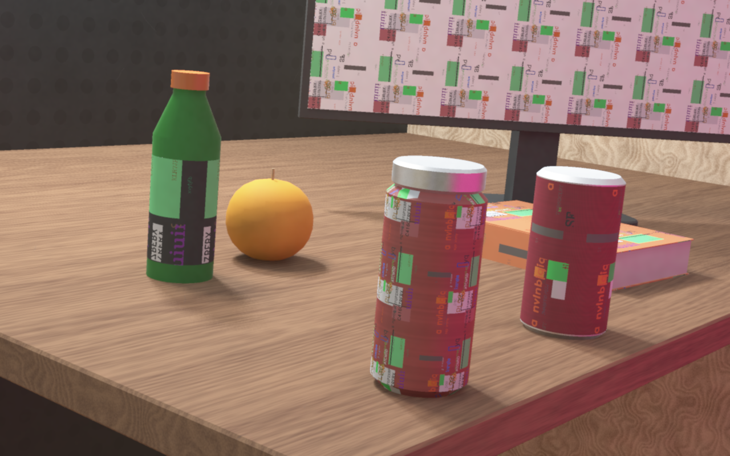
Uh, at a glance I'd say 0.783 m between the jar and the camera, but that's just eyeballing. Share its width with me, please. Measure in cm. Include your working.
Depth ≈ 65.0 cm
Opposite edges: (378, 272), (478, 282)
Size in the image = √((478 − 378)² + (282 − 272)²) = 100 px
Focal length ≈ 1080 px
Actual size = depth × size in the image / focal length = 65.0 × 100 / 1080 = 6.0 cm
